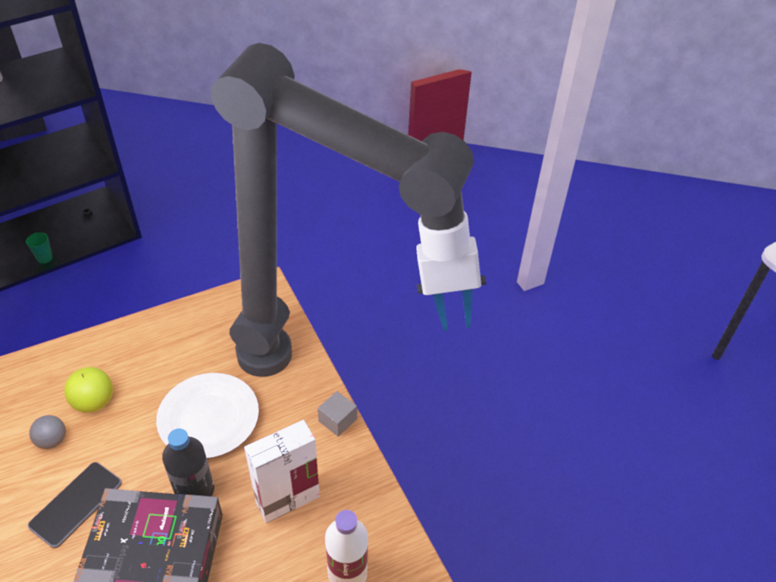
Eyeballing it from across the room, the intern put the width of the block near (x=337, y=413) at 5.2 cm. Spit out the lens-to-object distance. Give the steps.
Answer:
Actual size ≈ 6.3 cm
Endpoints: (324, 426), (350, 400)
Size in the image = √((350 − 324)² + (426 − 400)²) = 37 px
Focal length ≈ 790 px
Depth = focal length × actual size ÷ size in the image = 790 × 6.3 ÷ 37 = 134.5 cm
